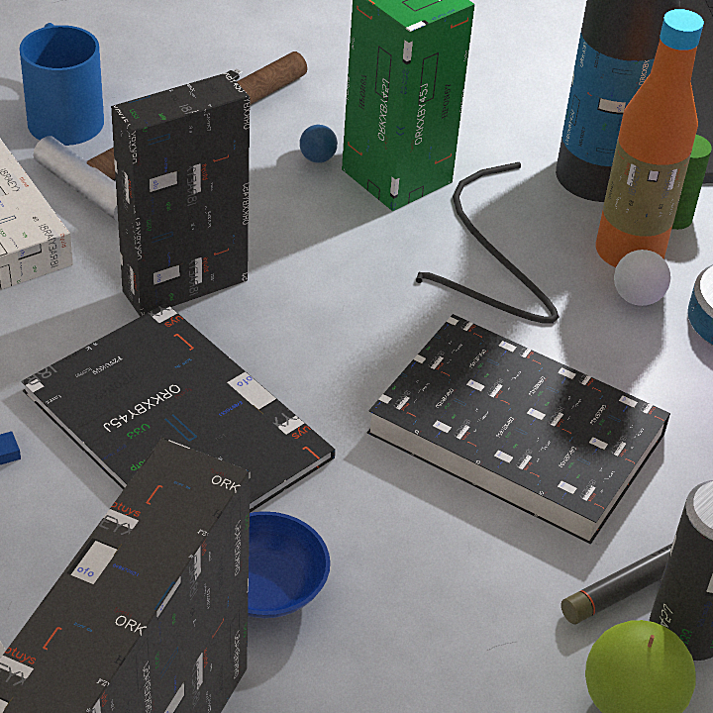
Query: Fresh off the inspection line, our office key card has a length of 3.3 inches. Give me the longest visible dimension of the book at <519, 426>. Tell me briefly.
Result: Probably 7.6 inches.
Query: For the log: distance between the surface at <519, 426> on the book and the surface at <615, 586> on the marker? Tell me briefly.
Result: Looks like 6 inches.
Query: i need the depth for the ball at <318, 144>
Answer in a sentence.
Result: The ball at <318, 144> sits about 56.5 inches away.
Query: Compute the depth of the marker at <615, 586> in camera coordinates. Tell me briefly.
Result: About 43.9 inches from the camera.
